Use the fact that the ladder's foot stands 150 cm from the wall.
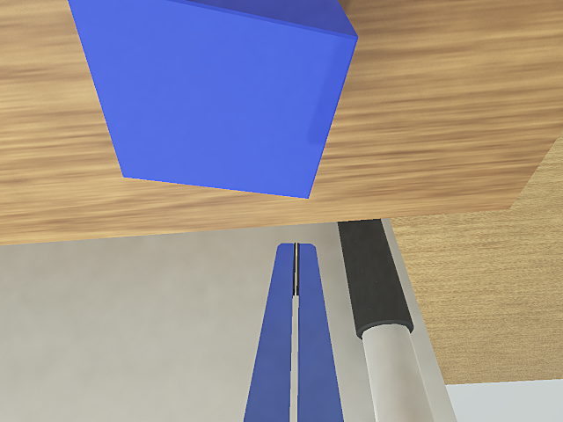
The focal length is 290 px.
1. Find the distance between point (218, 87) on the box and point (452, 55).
About 15.4 cm apart.
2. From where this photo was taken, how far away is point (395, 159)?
Approximately 22.9 cm.
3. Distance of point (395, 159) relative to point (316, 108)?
14.7 cm
